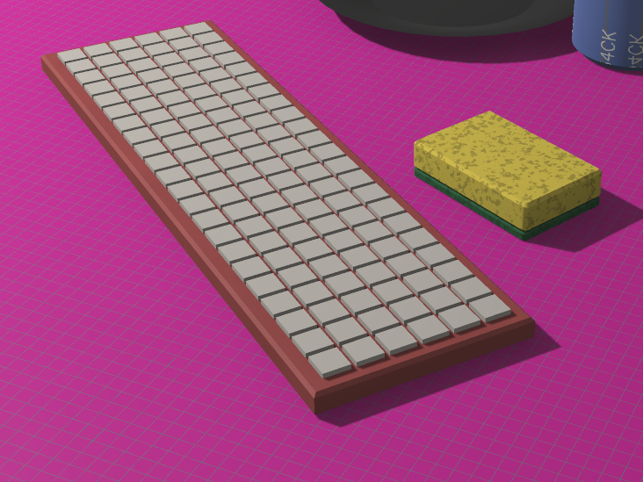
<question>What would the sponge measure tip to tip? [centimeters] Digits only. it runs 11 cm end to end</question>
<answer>11</answer>
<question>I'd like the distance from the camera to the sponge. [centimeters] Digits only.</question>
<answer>89</answer>
